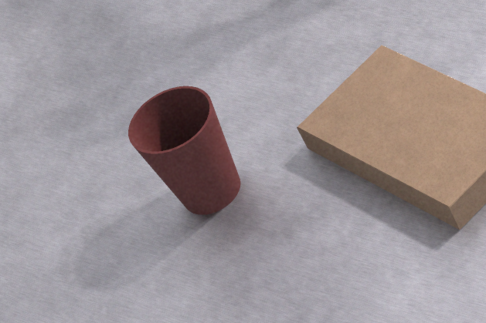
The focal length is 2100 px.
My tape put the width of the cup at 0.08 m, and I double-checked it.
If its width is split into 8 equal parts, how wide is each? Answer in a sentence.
That would be 0.01 m.
